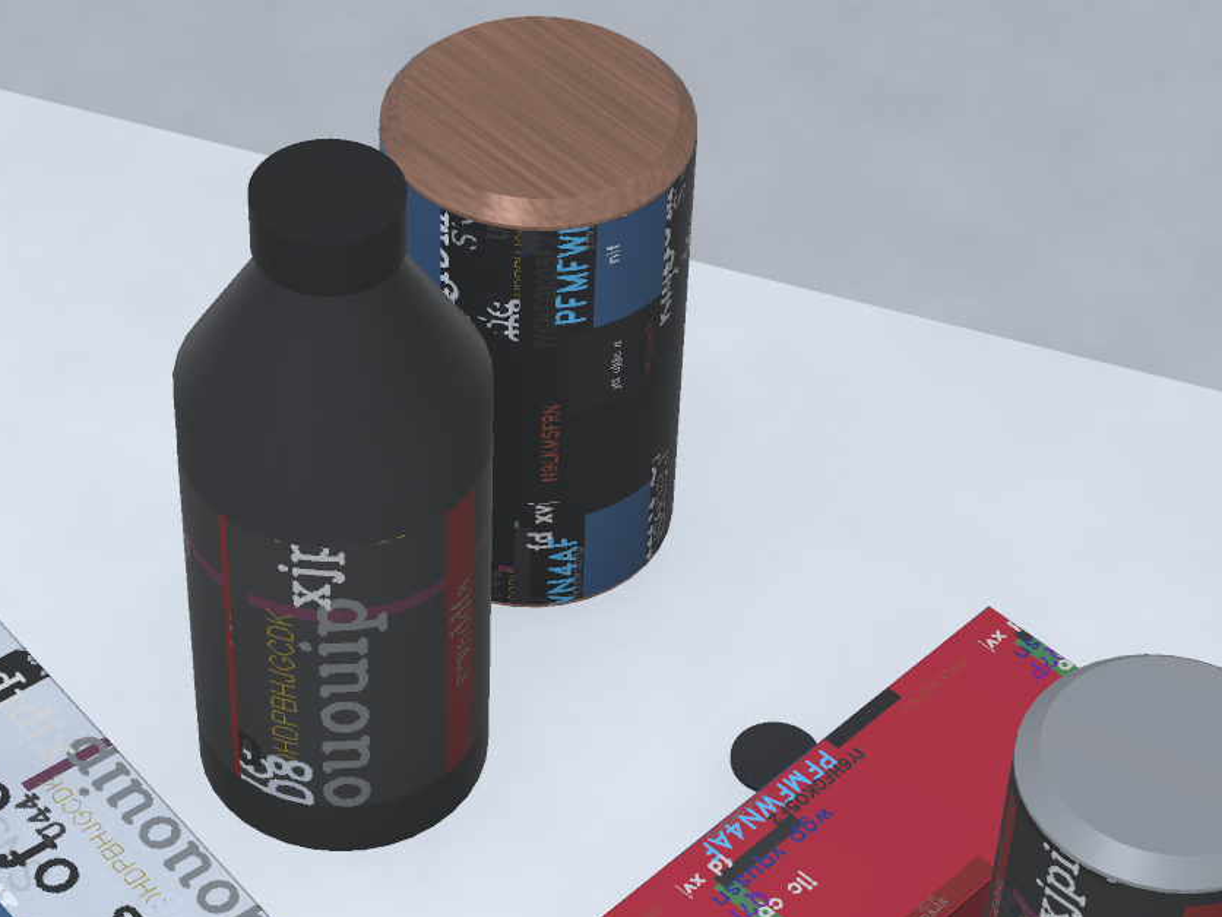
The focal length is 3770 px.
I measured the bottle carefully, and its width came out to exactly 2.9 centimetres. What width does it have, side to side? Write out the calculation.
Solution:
Actual size ≈ 2.9 cm (given)
So the width is 2.9 cm.
